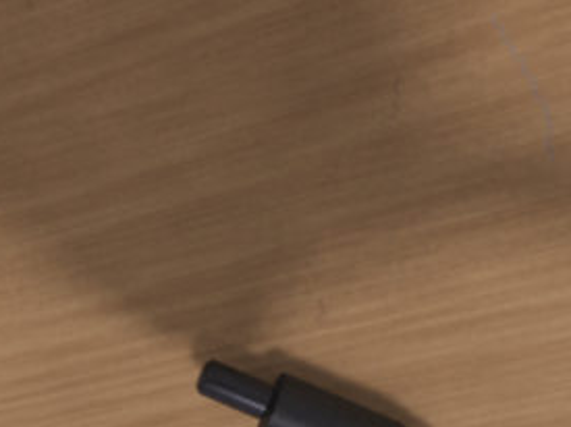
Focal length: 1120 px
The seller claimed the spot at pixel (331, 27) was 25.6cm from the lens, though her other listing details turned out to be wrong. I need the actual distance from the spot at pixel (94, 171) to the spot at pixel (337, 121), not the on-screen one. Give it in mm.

35

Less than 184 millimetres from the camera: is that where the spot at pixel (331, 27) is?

Yes

